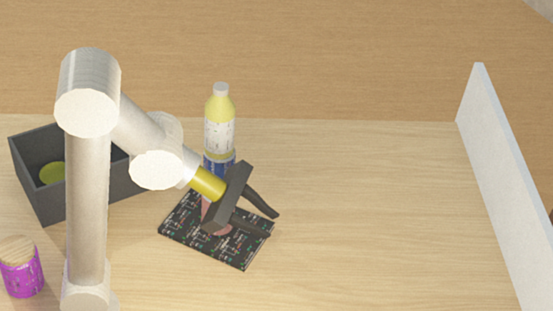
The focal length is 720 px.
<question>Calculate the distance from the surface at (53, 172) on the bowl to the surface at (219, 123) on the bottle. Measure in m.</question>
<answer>The distance is about 0.56 meters.</answer>
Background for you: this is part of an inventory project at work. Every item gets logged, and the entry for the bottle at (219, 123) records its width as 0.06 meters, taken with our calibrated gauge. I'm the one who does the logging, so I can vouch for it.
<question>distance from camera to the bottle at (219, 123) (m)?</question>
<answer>Depth: 1.44 meters.</answer>
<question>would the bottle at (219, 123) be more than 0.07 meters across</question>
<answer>No</answer>
